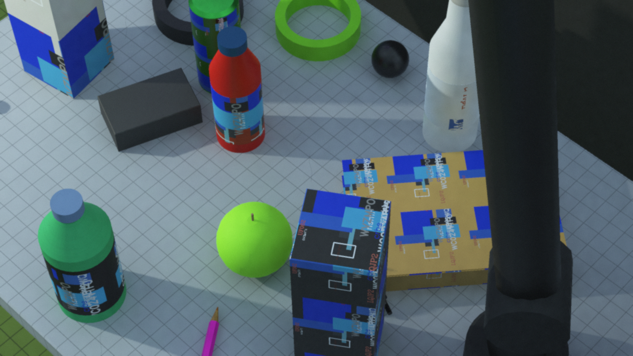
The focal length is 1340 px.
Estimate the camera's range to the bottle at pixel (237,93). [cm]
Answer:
138.3 cm
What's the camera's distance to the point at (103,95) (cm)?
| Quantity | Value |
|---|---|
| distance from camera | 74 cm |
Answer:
74 cm
